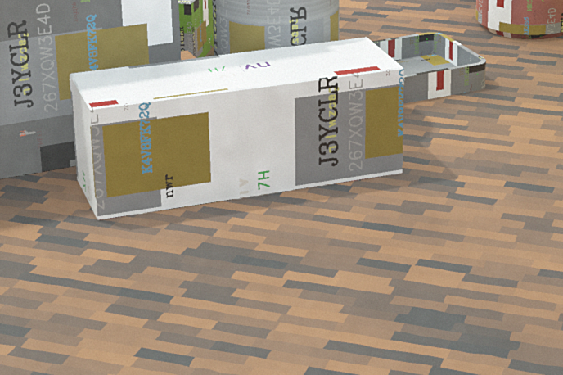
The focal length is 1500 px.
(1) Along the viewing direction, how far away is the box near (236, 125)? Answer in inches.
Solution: Maybe 34.5 in.
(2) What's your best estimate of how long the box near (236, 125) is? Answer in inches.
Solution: Maybe 7.8 in.
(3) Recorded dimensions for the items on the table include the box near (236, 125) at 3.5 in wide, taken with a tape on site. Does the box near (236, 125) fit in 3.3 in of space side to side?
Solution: nope
